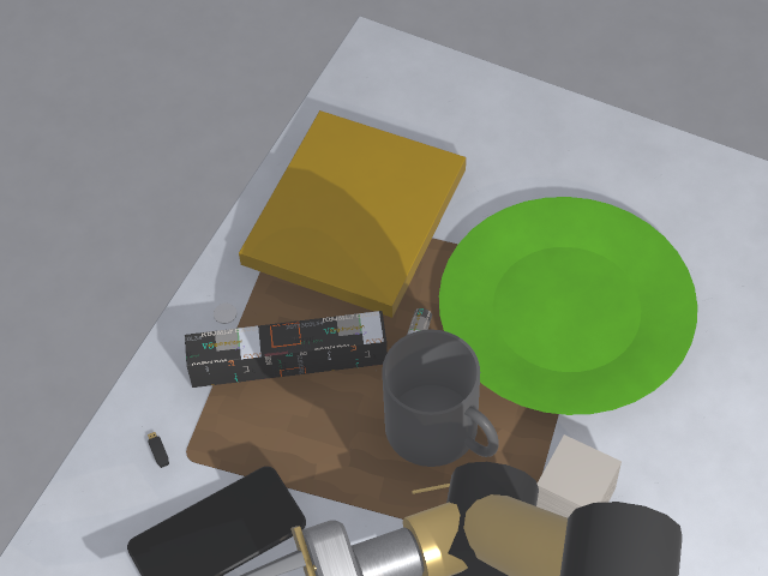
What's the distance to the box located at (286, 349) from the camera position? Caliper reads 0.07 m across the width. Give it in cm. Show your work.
Real size ≈ 7.0 cm (given)
Edges: (282, 323), (289, 375)
Apparent size = √((289 - 282)² + (375 - 323)²) = 52 px
Focal length ≈ 1580 px
Distance from the camera = focal length · real size / apparent size = 1580 · 7.0 / 52 = 212.7 cm
